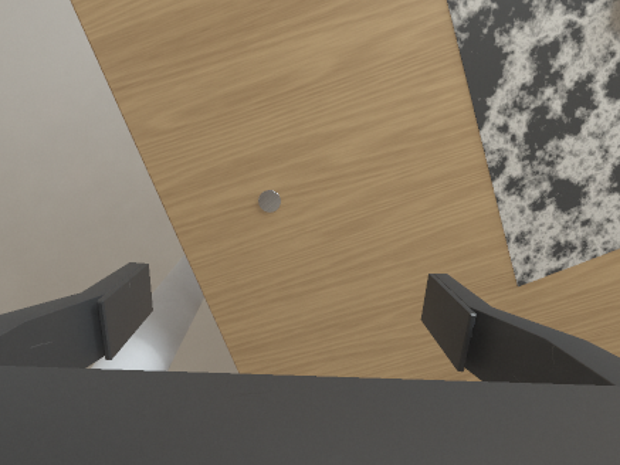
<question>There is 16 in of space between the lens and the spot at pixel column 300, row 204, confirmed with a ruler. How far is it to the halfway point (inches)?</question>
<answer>That would be 8 in.</answer>
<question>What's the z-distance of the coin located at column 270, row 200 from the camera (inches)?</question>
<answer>The depth is 16 in.</answer>
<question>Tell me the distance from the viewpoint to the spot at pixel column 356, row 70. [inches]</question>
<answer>That's 15 in.</answer>
